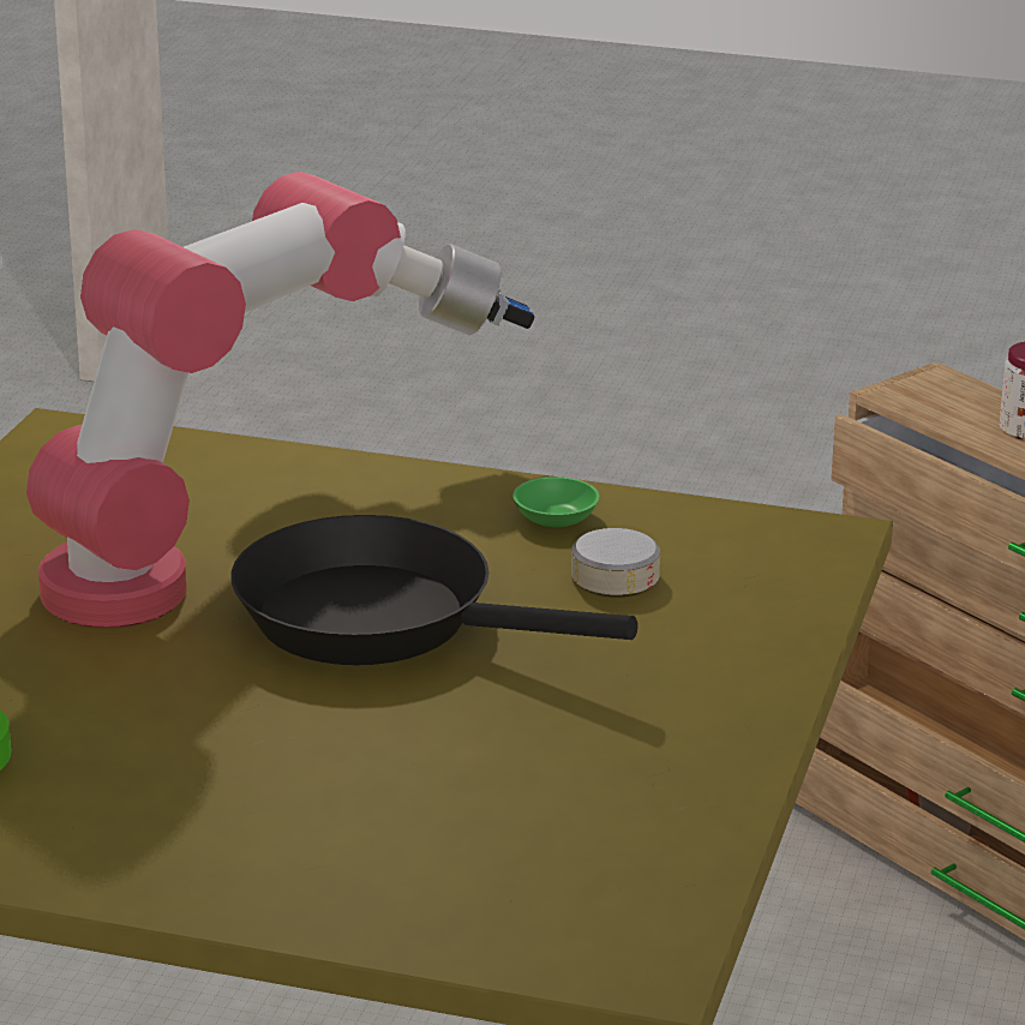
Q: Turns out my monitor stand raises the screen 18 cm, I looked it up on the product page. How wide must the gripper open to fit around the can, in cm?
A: 8cm
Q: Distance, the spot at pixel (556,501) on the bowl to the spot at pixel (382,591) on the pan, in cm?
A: 25cm
